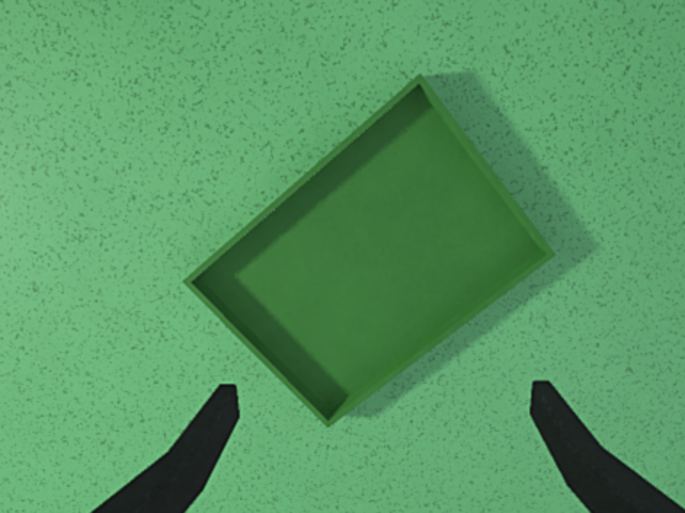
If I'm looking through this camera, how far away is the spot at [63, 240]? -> 12.9 in
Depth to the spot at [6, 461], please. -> 14.5 in
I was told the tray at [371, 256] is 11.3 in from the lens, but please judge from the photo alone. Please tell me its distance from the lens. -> 12.4 in
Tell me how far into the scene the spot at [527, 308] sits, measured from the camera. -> 12.6 in
